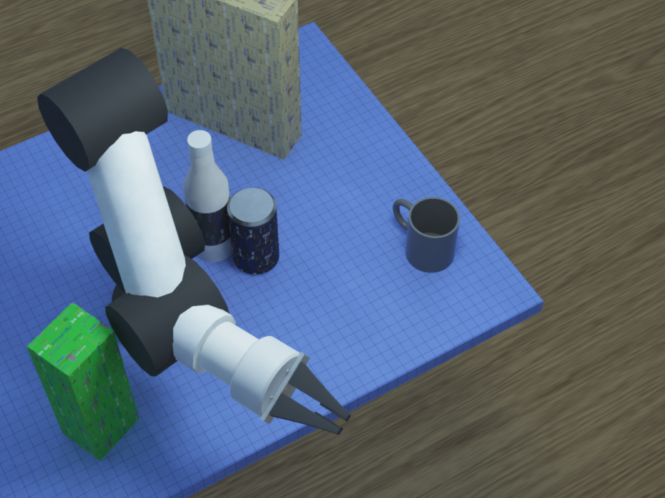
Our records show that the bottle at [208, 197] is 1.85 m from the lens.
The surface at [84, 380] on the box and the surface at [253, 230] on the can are 0.4 m apart.
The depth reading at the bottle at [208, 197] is 1.85 m.
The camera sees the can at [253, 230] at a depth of 1.87 m.
